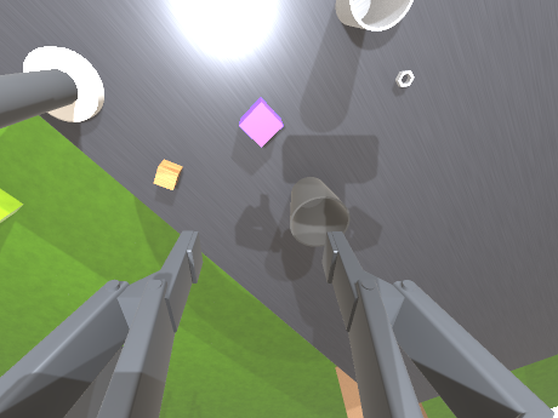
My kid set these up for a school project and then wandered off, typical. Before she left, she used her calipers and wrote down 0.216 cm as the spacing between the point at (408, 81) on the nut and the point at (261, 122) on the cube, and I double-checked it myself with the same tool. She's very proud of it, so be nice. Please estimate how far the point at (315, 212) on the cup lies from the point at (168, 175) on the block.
Approx. 0.249 meters

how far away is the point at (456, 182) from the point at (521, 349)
Approx. 0.653 meters

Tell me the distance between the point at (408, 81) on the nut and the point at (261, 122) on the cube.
That 0.216 cm doesn't fit this picture. I'd estimate 0.216 meters.

